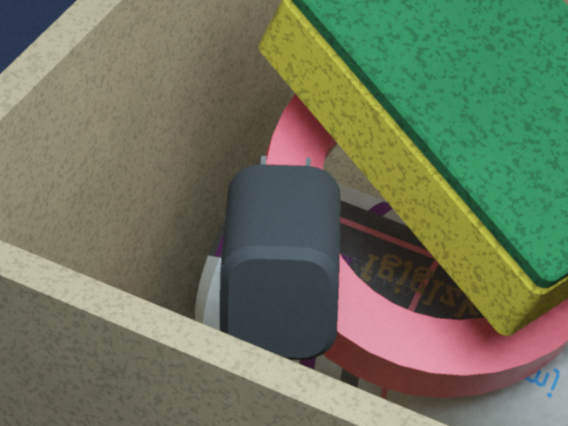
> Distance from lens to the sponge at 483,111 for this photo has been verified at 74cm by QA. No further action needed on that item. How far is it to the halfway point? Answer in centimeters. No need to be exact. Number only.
37
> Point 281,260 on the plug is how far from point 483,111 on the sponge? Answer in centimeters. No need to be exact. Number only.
9
